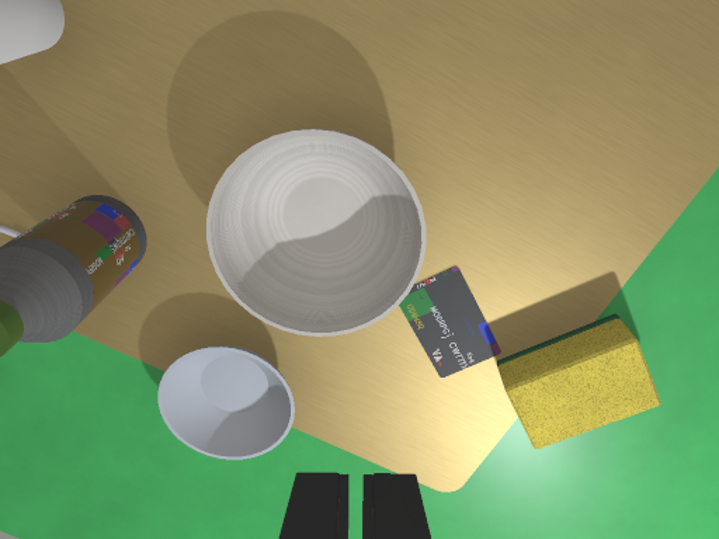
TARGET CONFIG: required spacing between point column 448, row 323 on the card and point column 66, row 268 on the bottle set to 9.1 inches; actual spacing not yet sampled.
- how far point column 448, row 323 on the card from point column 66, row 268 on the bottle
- About 10.6 inches apart.
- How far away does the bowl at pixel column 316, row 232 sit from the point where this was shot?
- It's about 16.6 inches away.
